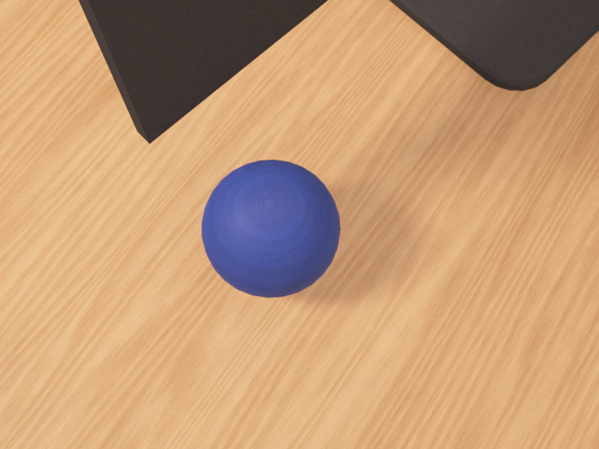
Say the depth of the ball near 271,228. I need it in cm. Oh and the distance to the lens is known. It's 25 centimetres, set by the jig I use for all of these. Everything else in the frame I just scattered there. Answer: 25 centimetres
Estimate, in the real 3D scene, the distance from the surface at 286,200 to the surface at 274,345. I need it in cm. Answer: 7.1 centimetres
